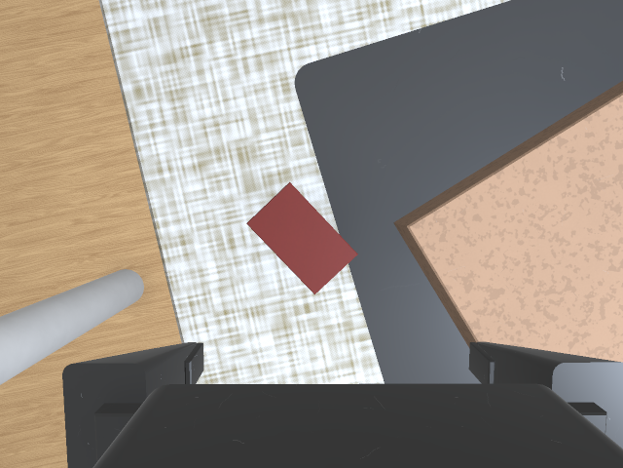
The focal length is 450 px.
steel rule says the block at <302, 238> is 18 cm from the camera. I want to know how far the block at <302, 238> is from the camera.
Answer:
18 cm.
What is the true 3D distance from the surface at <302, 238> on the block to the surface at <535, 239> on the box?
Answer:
9.9 cm.
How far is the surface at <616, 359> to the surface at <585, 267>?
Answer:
4.3 cm.
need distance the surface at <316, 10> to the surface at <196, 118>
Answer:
7.7 cm.
